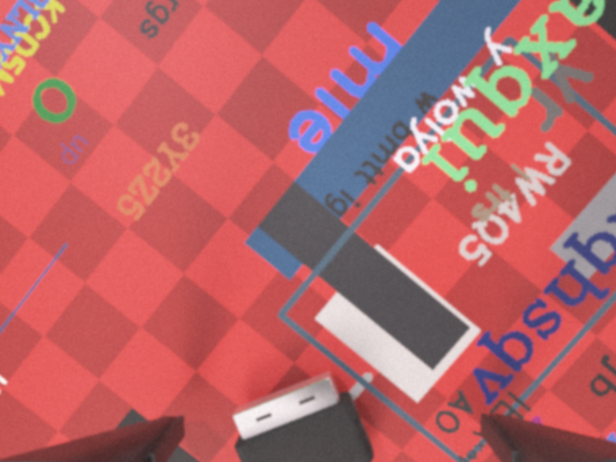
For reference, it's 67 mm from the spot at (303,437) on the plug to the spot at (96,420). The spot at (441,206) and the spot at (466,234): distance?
Approximately 11 mm
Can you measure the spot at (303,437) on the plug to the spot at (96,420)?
67 mm
